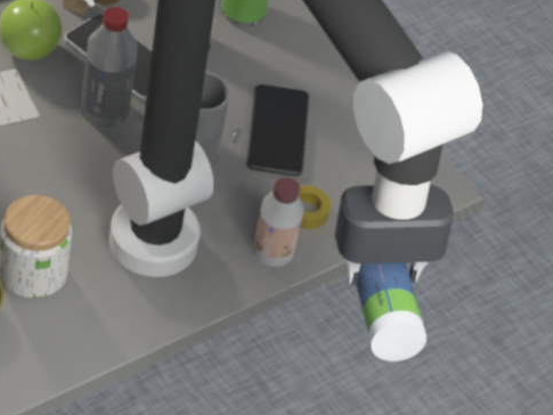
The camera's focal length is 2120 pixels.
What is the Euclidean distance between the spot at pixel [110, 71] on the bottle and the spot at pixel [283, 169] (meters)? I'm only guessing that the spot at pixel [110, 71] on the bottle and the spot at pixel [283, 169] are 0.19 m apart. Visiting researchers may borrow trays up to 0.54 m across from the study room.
About 0.25 m apart.
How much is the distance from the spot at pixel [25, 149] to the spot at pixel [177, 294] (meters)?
About 0.28 m, straight-line.
